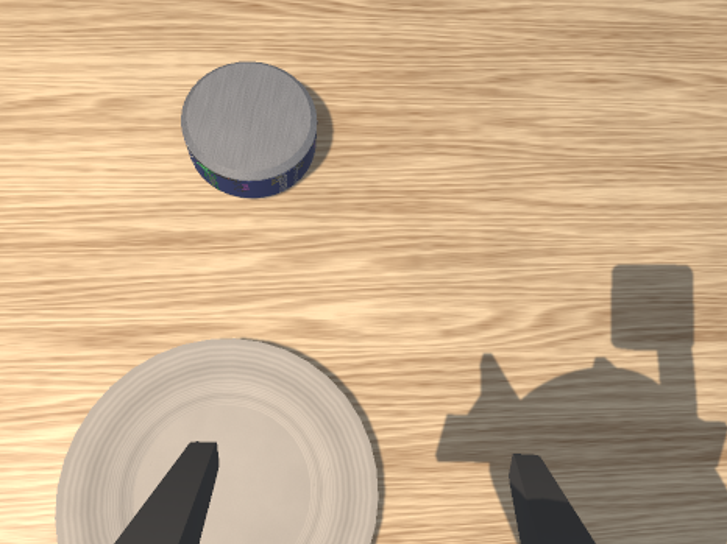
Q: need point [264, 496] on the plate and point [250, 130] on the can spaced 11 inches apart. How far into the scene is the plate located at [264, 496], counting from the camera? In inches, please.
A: 14.7 inches
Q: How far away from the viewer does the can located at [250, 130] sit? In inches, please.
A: 16.1 inches
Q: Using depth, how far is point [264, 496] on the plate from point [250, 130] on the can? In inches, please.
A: 8.7 inches
